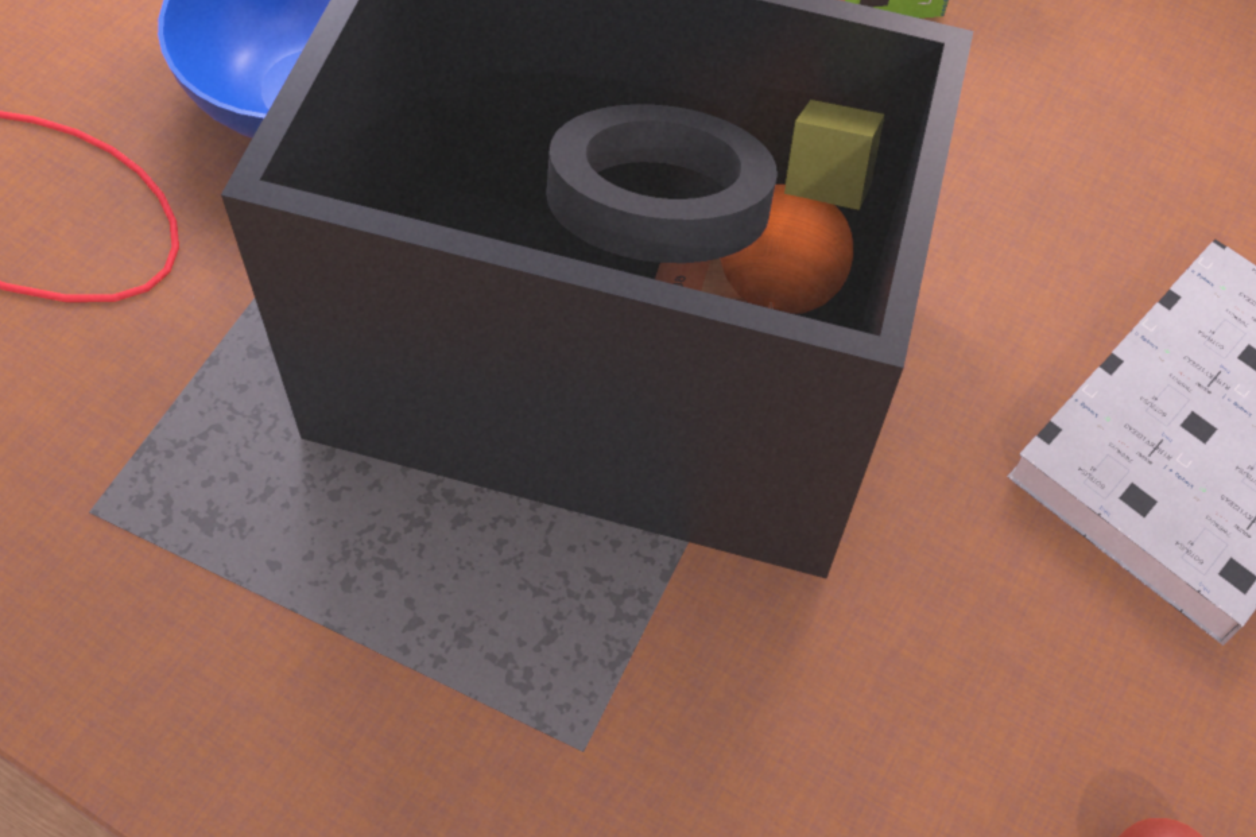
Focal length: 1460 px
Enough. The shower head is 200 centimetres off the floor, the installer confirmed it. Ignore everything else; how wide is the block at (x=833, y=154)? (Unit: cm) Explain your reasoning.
Distance ≈ 71.4 cm
Edges: (793, 146), (875, 162)
Size in pixels = √((875 − 793)² + (162 − 146)²) = 84 px
Actual size = distance × size in pixels / focal length = 71.4 × 84 / 1460 = 4.1 cm
